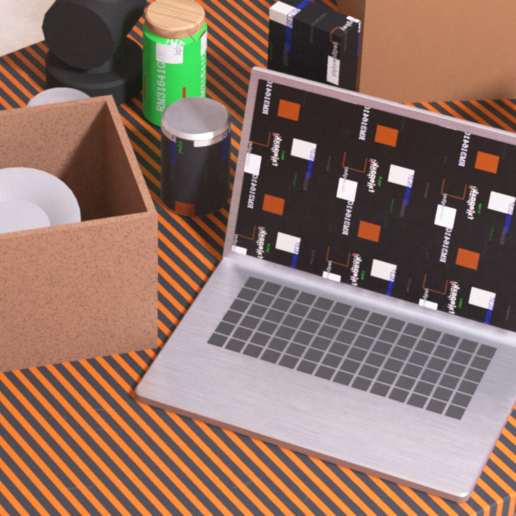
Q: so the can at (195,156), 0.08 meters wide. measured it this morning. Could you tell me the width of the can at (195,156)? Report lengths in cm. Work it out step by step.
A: Physical span ≈ 8.0 cm, as given
So the width is 8.0 cm.
